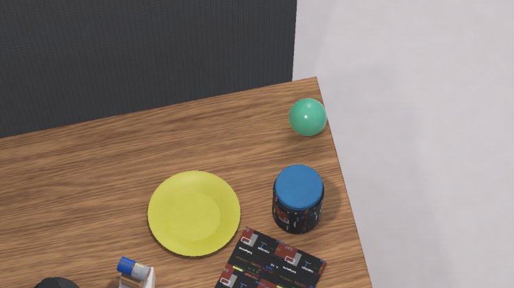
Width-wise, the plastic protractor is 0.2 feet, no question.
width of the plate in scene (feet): 0.5
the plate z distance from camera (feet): 8
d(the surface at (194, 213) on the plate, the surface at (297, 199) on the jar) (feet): 0.7
